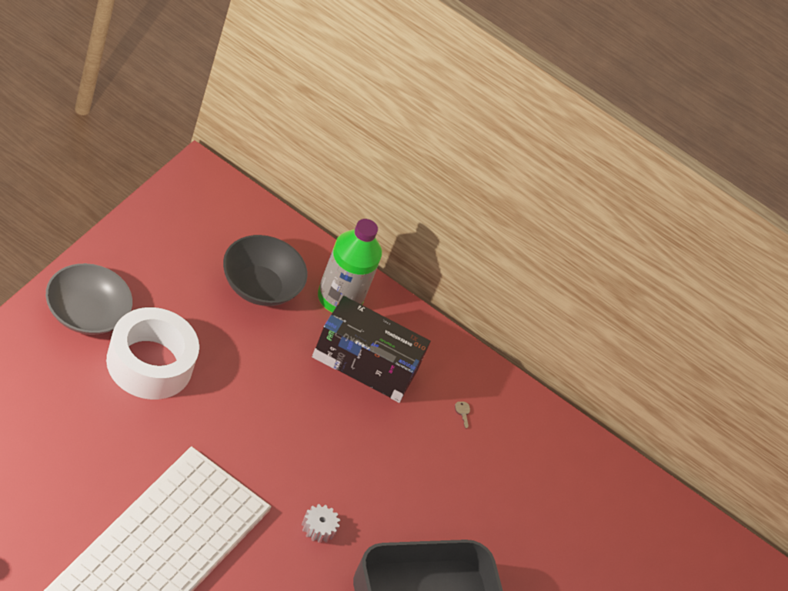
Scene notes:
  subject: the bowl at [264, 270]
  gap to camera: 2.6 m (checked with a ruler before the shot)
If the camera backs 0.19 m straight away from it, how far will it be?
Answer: 2.79 m
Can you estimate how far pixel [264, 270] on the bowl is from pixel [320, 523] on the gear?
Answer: 0.35 m
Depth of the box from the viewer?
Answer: 2.5 m
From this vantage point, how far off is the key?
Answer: 2.55 m
